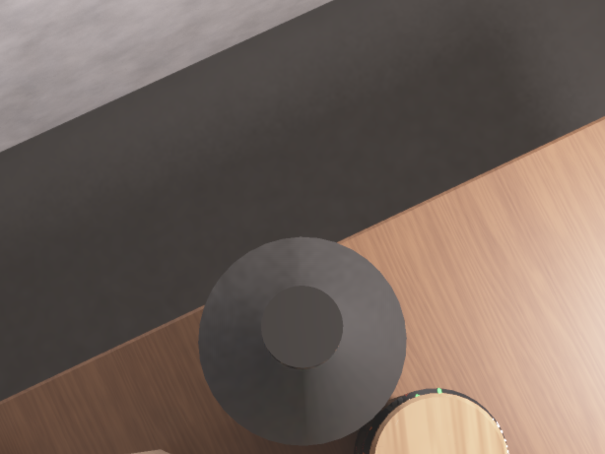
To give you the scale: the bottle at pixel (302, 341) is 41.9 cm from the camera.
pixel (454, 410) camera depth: 55 cm
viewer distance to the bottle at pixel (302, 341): 41.9 cm
